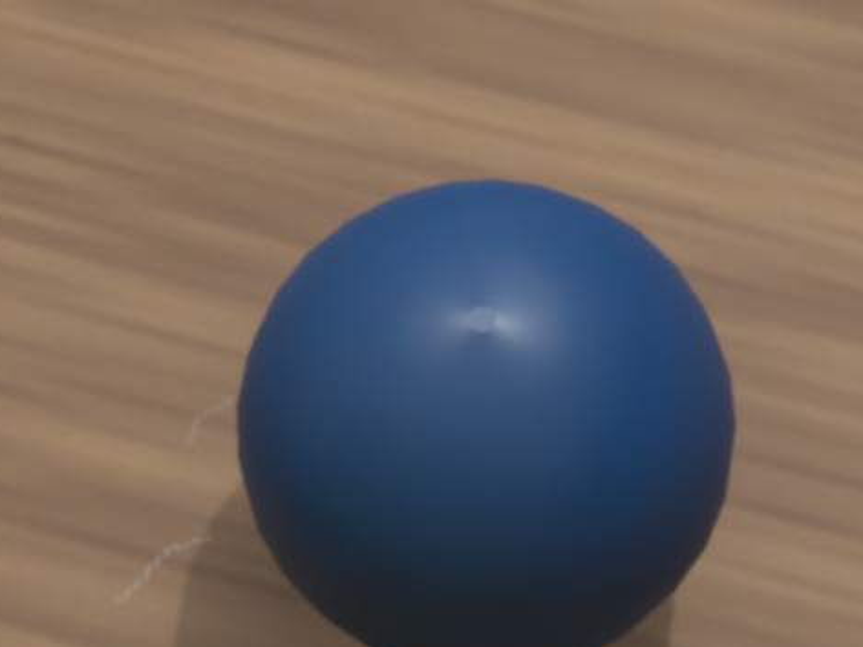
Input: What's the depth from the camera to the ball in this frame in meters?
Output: 0.324
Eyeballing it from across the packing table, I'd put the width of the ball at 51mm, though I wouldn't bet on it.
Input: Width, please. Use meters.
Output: 0.055
